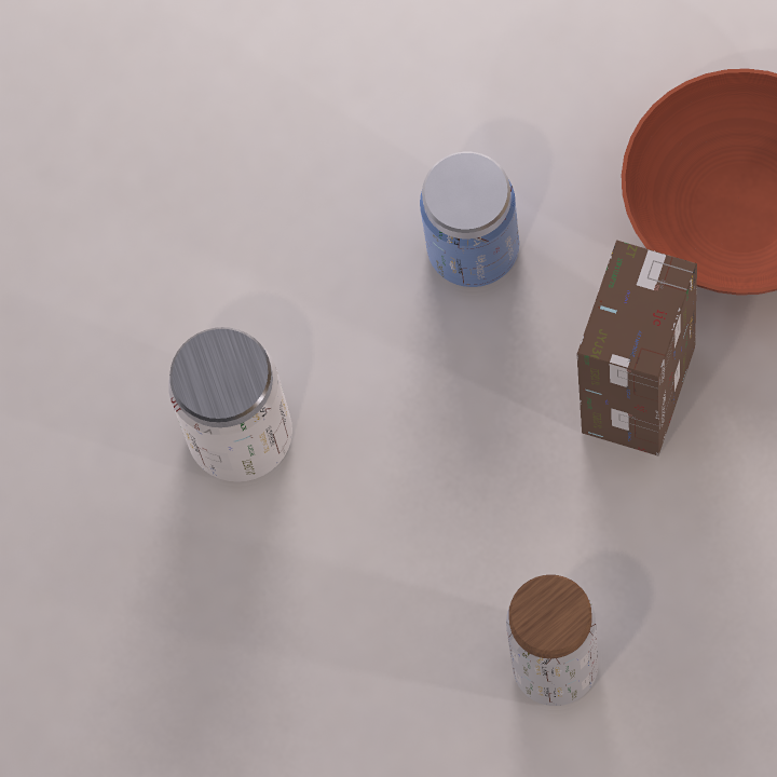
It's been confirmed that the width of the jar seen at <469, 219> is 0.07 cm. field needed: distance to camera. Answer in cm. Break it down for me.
0.07 cm can't be right, so I'll go by the picture.
True size ~ 6.6 cm
Opposite edges: (423, 225), (516, 213)
Size in pixels = sqrt((516 - 423)**2 + (225 - 213)**2) = 94 px
Focal length ~ 3590 px
Distance from the camera = focal length * true size / size in pixels = 3590 * 6.6 / 94 = 252.1 cm
